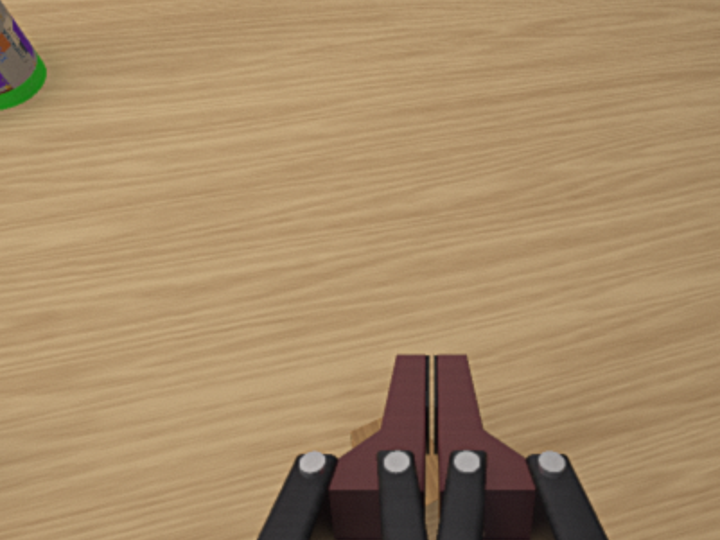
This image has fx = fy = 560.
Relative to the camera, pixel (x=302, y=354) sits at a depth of 14 in.
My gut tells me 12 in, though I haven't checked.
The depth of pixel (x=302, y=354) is 14 in.
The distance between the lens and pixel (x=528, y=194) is 16 in.
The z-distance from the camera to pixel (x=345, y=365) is 14 in.
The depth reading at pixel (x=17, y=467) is 14 in.
